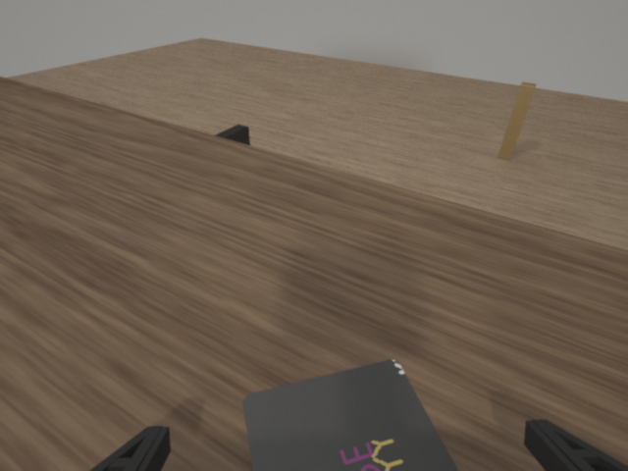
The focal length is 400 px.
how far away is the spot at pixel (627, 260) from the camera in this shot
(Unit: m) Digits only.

0.187

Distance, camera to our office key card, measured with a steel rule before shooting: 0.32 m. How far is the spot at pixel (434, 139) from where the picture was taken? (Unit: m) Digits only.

2.747

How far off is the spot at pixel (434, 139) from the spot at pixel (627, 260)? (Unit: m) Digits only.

2.735

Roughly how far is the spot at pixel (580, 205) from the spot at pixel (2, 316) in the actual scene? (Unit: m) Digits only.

2.443

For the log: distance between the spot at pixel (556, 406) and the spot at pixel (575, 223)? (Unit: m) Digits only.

2.165

